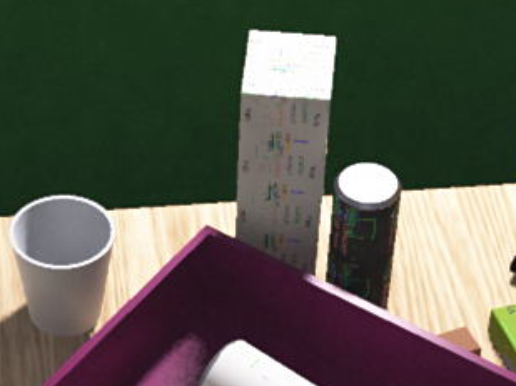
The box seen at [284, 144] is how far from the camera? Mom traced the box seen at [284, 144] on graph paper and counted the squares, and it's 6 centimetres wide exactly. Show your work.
Real size ≈ 6.0 cm (given)
Opposite edges: (240, 149), (324, 156)
Size in the image = √((324 − 240)² + (156 − 149)²) = 84 px
Focal length ≈ 2090 px
Depth = focal length × real size ÷ size in the image = 2090 × 6.0 ÷ 84 = 149.3 cm
